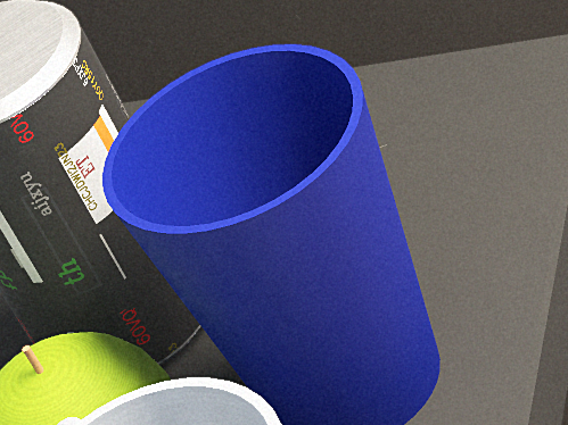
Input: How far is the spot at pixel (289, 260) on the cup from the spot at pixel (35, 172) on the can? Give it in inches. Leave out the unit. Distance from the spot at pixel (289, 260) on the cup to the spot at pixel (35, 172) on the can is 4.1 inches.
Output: 4.1
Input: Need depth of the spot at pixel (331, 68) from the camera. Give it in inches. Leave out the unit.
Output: 25.8
